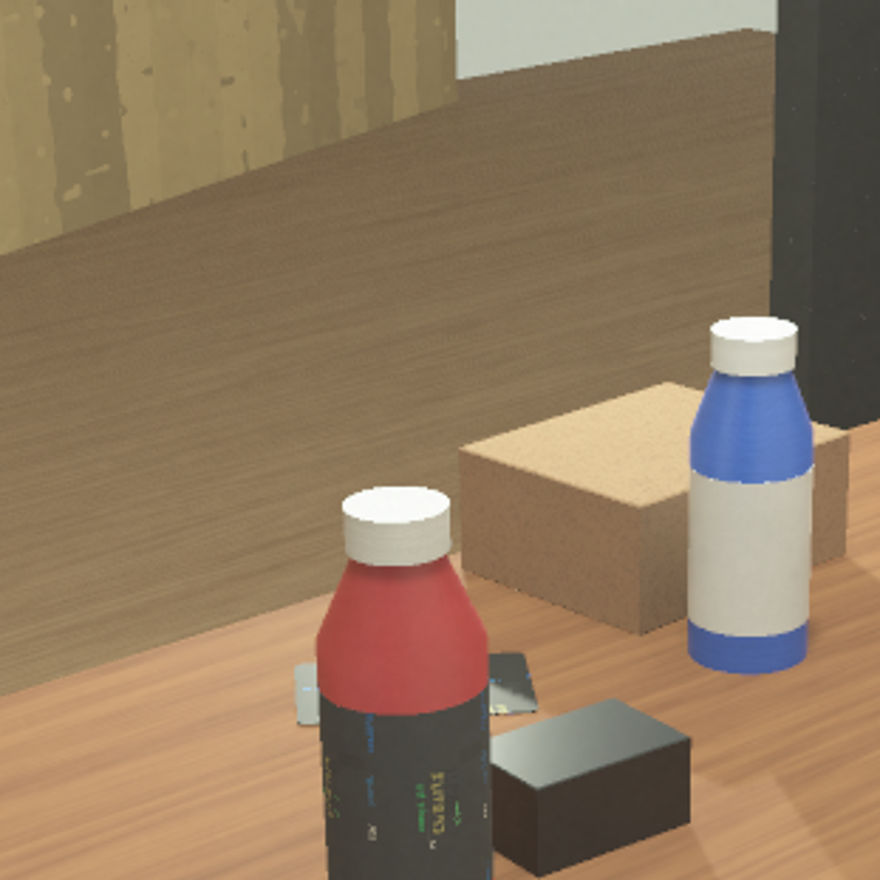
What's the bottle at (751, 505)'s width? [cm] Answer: The bottle at (751, 505) has a width of 4.3 cm.
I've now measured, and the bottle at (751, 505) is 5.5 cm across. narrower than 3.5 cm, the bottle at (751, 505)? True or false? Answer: False.
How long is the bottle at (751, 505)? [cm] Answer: The longest visible dimension of the bottle at (751, 505) is 16.3 cm.
